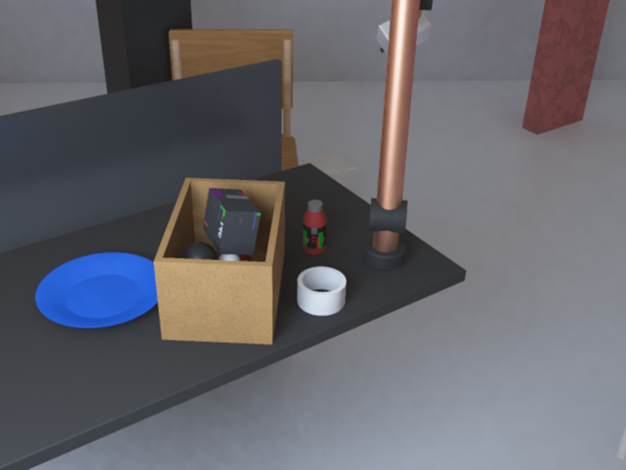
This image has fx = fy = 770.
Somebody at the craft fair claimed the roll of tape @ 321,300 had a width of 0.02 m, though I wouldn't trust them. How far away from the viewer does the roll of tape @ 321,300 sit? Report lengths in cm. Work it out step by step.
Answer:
Physical span ~ 9.0 cm
Edges: (297, 291), (345, 291)
Span in pixels = 345 - 297 = 48 px
Distance = focal length * physical span / span in pixels = 770 * 9.0 / 48 = 144.4 cm
